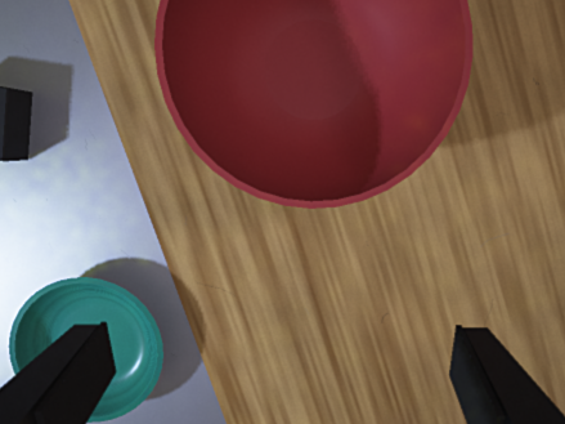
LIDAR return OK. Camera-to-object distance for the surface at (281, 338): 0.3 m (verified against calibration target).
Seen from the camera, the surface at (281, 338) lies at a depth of 0.3 m.
